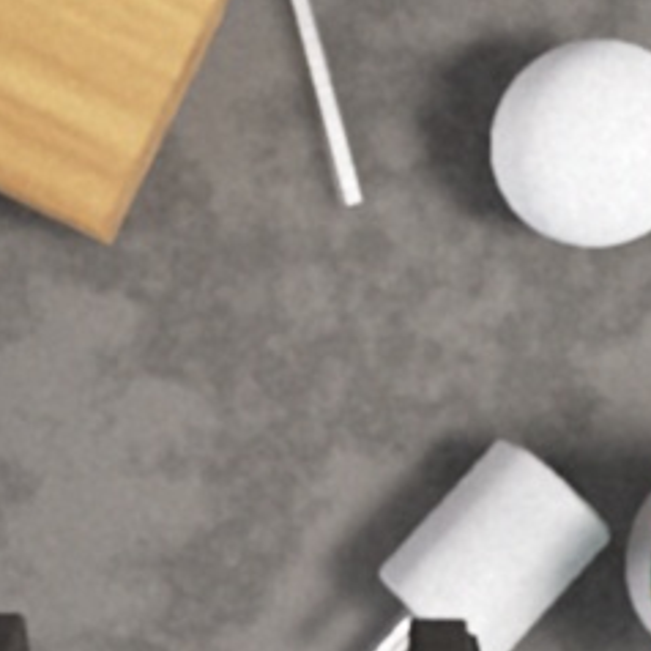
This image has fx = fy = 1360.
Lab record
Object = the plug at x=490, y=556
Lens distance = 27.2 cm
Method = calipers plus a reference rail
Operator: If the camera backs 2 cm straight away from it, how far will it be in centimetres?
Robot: Going by the figure you gave, it's 29.2 cm.
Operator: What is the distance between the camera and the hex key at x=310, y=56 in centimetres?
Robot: The camera is 28.9 cm from the hex key at x=310, y=56.
